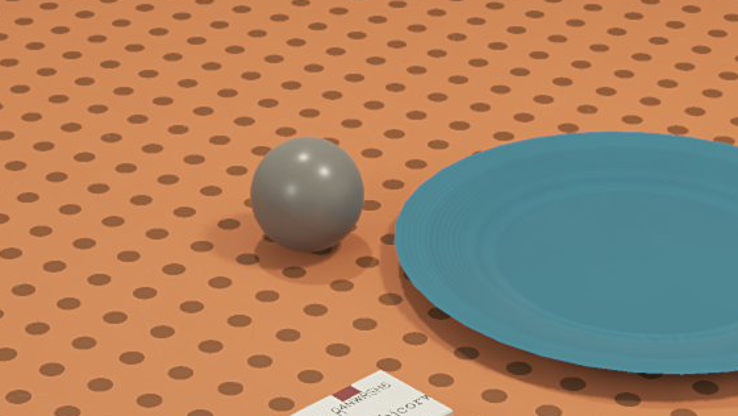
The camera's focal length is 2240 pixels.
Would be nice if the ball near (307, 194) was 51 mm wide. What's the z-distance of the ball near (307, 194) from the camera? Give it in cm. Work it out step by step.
True size ≈ 5.5 cm
Edge pixels: (250, 194), (363, 194)
Size in the image = 363 - 250 = 113 px
Distance from the camera = focal length × true size / size in the image = 2240 × 5.5 / 113 = 109.0 cm
